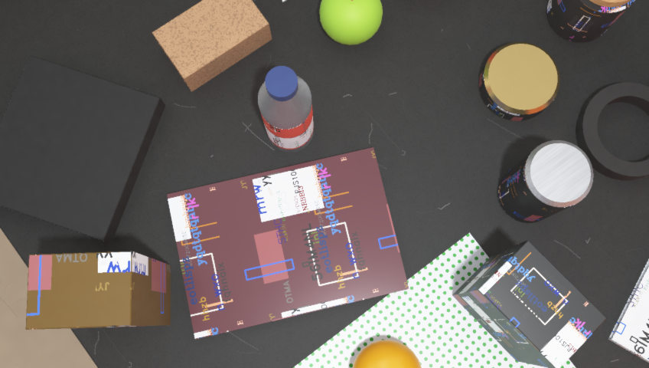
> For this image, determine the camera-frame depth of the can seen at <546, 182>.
0.693 m.
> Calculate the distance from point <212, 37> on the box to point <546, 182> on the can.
0.387 m.
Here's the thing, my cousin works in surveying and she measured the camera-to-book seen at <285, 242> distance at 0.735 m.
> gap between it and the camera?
0.735 m.
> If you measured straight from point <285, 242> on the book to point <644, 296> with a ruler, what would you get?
0.363 m.
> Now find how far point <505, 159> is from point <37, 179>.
0.481 m.
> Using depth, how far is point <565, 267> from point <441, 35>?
0.278 m.
